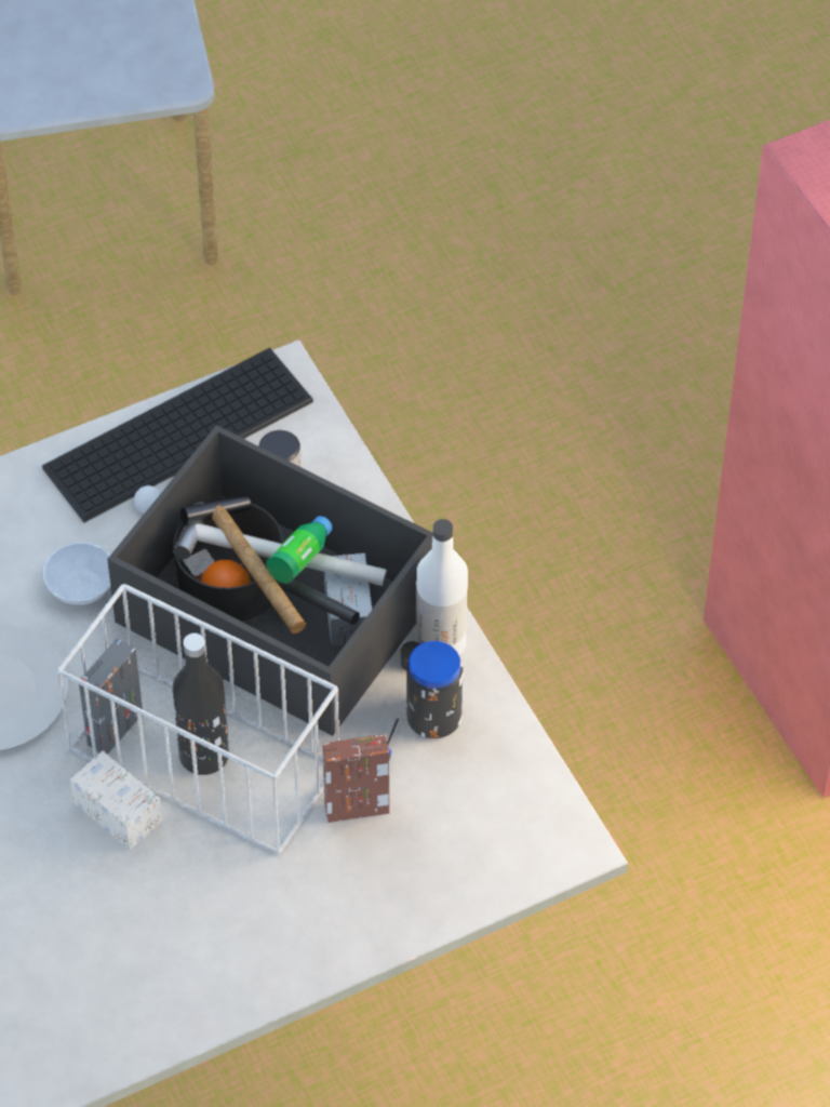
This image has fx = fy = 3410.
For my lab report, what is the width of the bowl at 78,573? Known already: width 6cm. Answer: 6cm
